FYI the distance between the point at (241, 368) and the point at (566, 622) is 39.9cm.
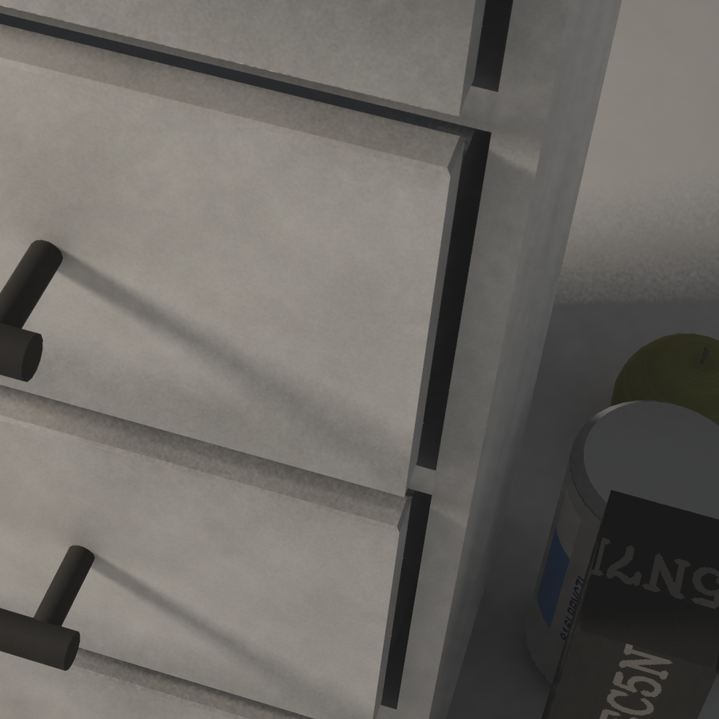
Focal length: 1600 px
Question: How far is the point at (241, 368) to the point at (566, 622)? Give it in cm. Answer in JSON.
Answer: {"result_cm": 39.9}

